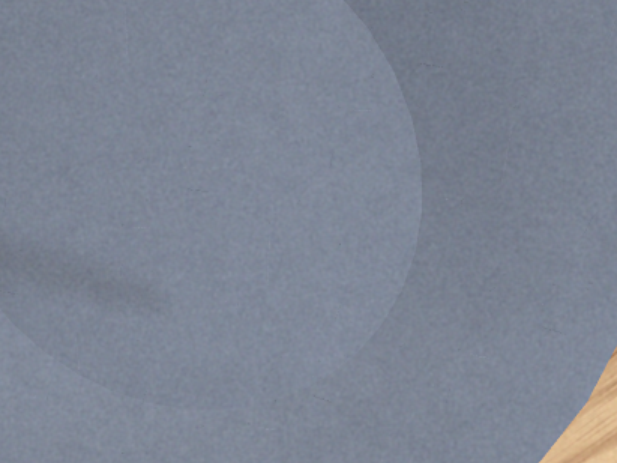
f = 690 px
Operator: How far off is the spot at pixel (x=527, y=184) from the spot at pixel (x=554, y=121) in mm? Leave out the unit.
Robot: 12
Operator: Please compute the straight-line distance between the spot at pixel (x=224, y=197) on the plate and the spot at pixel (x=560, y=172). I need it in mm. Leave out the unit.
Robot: 65
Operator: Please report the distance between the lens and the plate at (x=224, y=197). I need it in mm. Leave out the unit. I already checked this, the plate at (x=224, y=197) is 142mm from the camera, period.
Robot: 142
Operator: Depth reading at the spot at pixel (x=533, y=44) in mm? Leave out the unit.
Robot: 113
